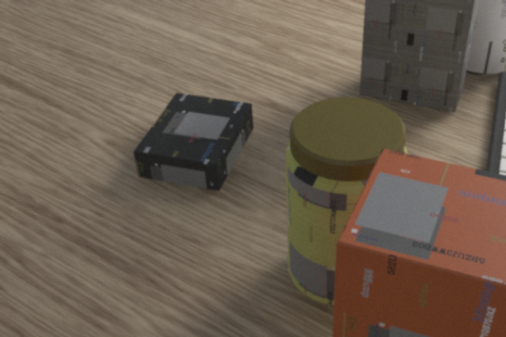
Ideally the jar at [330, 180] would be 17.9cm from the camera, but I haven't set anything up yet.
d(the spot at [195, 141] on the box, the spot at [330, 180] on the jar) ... 19.7cm
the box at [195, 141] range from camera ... 55.8cm
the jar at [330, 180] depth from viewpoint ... 39.4cm
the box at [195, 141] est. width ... 7.9cm
